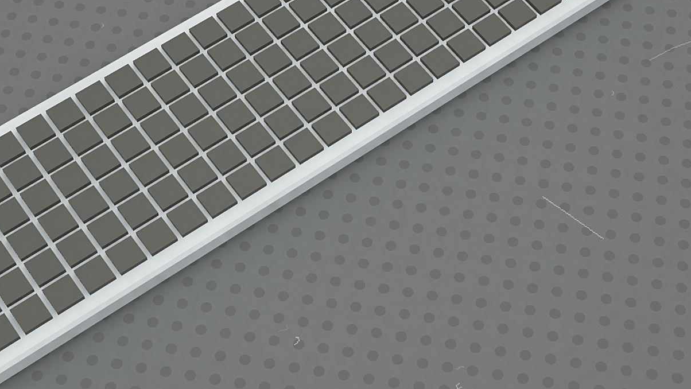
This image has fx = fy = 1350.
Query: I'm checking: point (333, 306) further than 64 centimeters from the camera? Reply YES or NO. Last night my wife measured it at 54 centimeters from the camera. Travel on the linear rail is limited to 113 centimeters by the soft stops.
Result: NO
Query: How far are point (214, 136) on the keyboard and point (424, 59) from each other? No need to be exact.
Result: 10 centimeters
